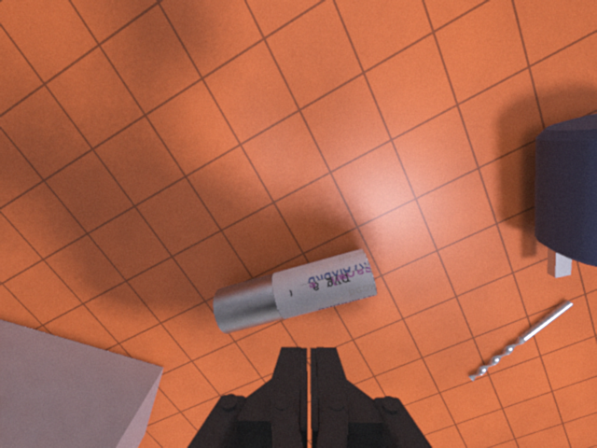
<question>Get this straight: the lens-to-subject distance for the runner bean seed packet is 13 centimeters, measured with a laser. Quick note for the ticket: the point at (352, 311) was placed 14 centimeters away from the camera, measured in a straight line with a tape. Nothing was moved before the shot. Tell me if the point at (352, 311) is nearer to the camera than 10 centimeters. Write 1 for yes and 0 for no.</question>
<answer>0</answer>
